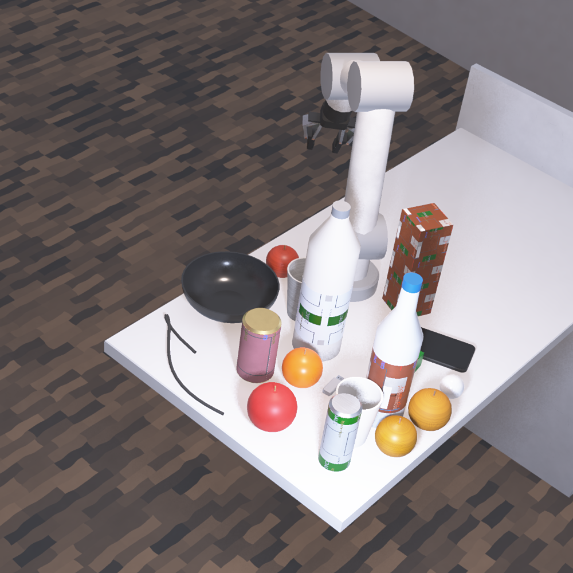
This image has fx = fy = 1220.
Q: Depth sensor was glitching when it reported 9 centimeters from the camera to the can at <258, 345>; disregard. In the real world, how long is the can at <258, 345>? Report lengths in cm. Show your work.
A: Depth ≈ 207.8 cm
Opposite edges: (254, 383), (263, 308)
Size in the image = √((263 − 254)² + (383 − 308)²) = 76 px
Physical size = depth × size in the image / focal length = 207.8 × 76 / 1220 = 12.9 cm
